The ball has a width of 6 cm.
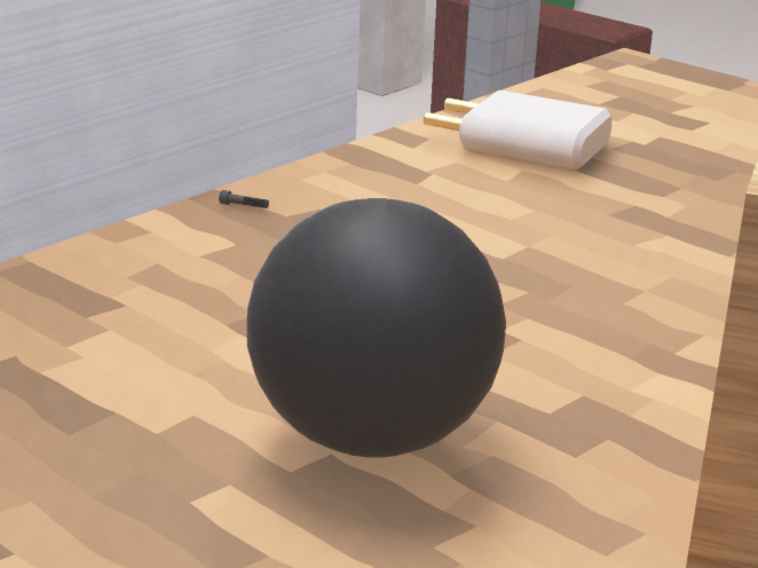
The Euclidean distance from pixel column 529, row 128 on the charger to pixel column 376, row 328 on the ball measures 23 cm.
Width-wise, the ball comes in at 6 cm.
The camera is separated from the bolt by 50 cm.
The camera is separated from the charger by 54 cm.
